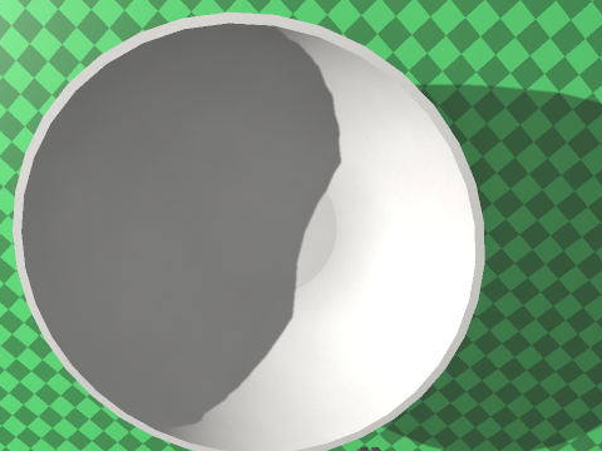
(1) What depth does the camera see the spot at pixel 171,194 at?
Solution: 20.9 cm
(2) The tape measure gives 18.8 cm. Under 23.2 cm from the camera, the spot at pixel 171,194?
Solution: Yes
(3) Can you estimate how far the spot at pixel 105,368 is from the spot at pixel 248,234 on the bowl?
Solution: 6.9 cm
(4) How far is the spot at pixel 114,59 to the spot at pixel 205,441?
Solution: 12.7 cm
